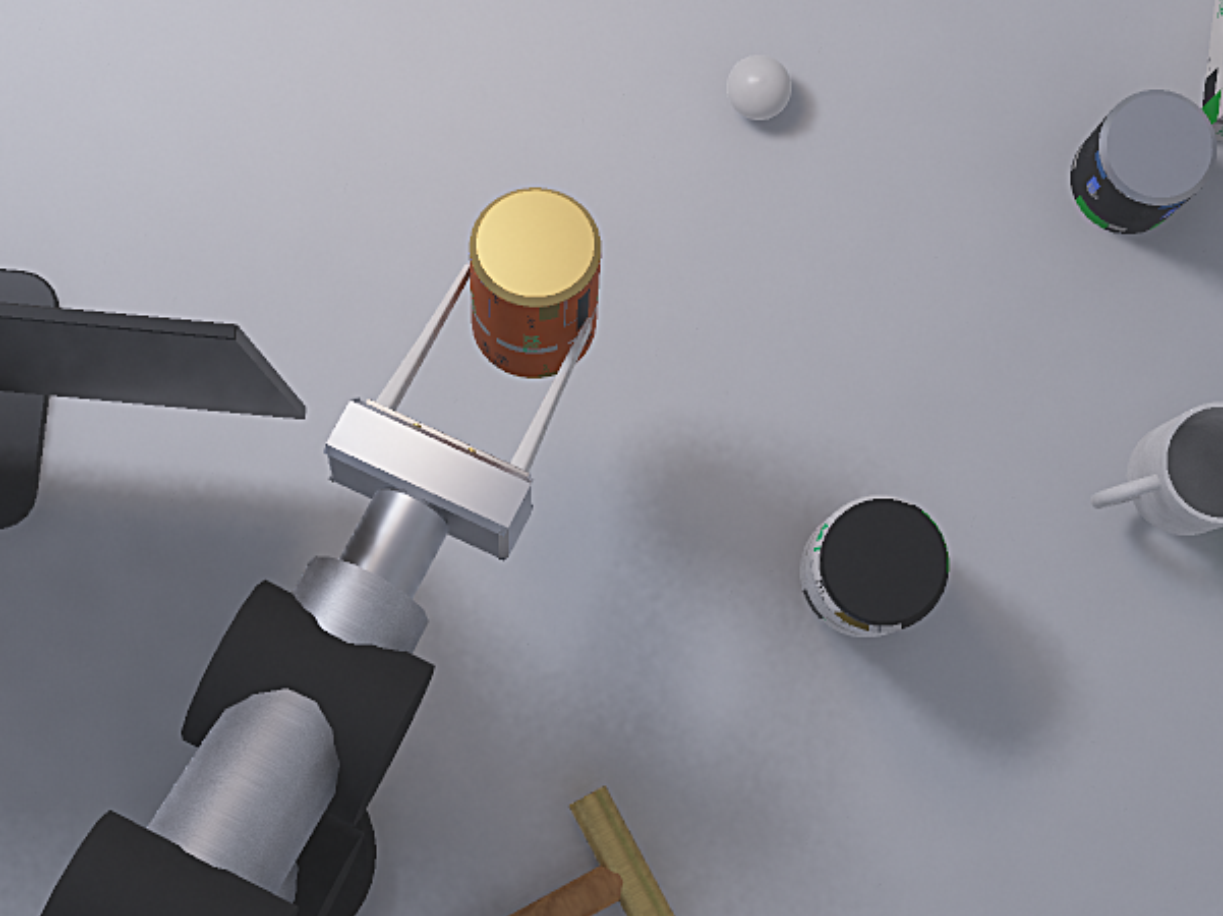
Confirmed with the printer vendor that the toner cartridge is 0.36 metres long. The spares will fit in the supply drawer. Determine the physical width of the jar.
For the jar, the width is 0.09 metres.

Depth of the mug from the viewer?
The z-distance from the camera to the mug is 1.81 metres.

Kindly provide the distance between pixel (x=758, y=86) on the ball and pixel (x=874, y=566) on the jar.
The 3D distance between pixel (x=758, y=86) on the ball and pixel (x=874, y=566) on the jar comes to 0.33 metres.

